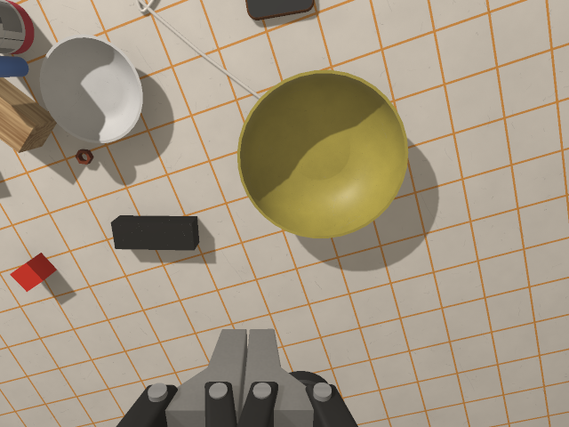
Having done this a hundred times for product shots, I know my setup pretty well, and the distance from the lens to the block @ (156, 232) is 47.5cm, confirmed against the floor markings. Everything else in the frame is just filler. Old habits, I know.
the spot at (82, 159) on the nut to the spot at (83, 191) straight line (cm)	4.2
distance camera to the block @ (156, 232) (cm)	47.5
